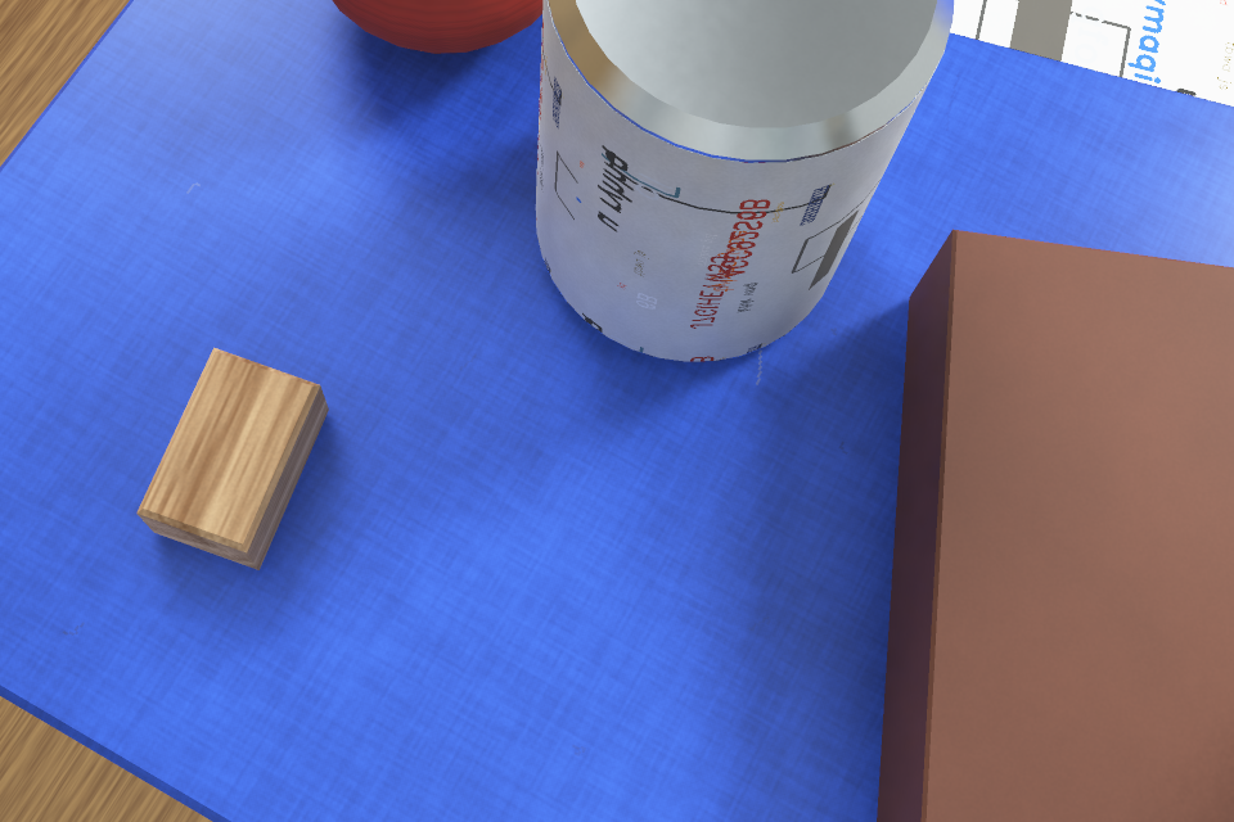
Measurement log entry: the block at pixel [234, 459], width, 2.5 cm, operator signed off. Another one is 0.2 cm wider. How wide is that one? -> That comes to 2.7 cm.
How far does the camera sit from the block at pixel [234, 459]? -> 29.4 cm from the camera.
